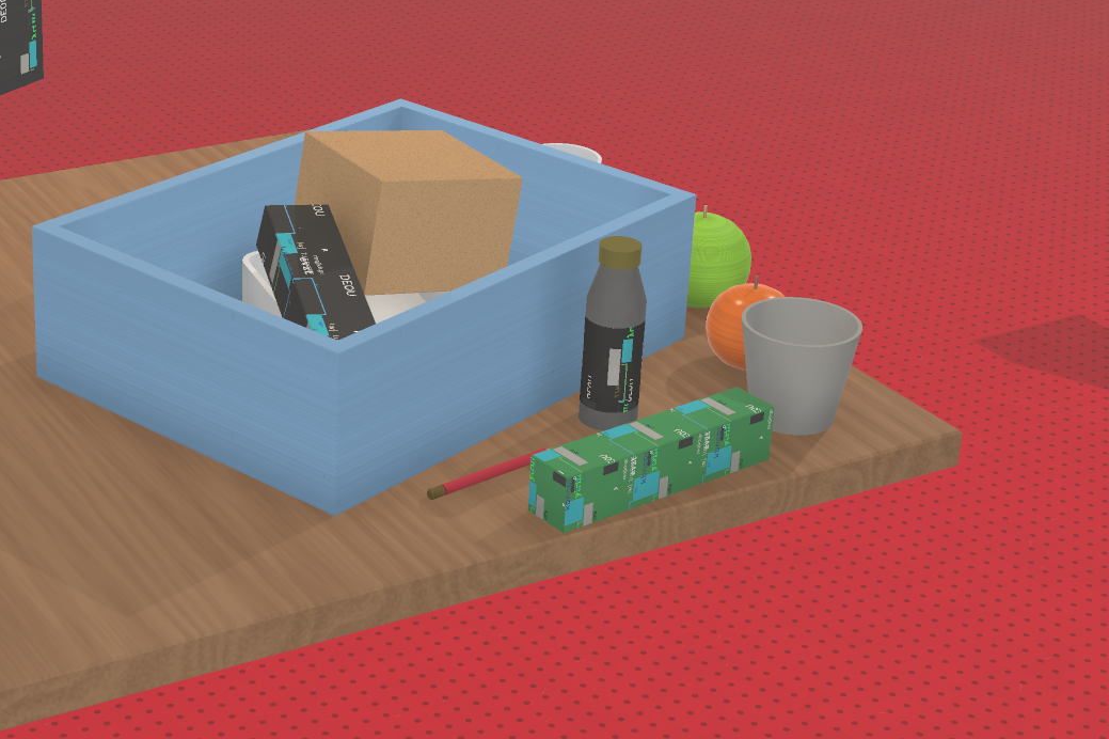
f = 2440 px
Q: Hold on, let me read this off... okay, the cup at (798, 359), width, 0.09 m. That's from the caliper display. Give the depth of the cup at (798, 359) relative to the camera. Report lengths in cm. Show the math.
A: True size: about 9.0 cm (from the question)
Endpoints: (746, 366), (850, 366)
Size in pixels = 850 - 746 = 104 px
Distance from the camera = focal length * true size / size in pixels = 2440 * 9.0 / 104 = 211.2 cm
